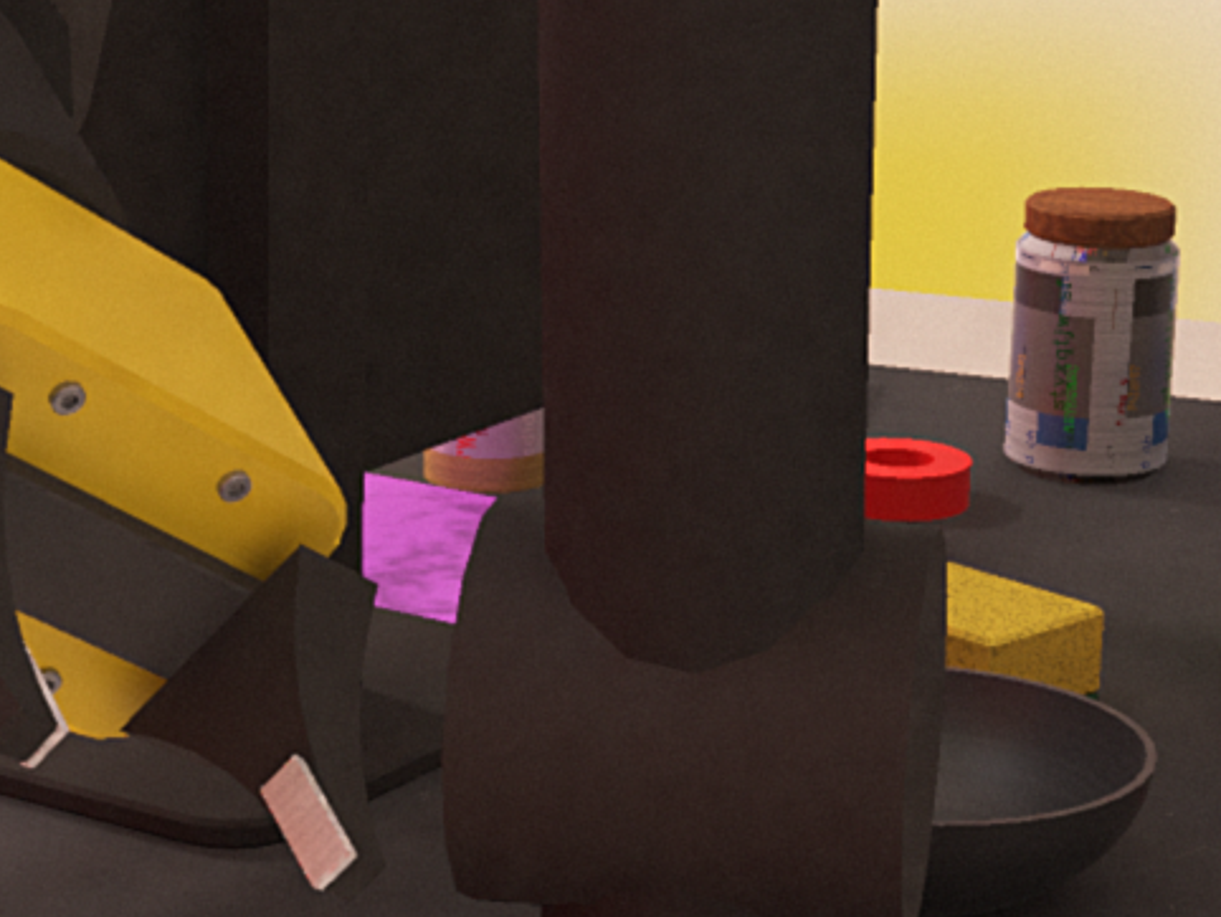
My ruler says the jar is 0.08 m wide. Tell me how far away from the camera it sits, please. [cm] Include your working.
True size: about 8.0 cm (your figure)
Opposite edges: (1010, 330), (1175, 341)
Size in pixels = sqrt((1175 - 1010)^2 + (341 - 330)^2) = 165 px
Focal length: about 3800 px
Distance from the camera = focal length * true size / size in pixels = 3800 * 8.0 / 165 = 184.2 cm
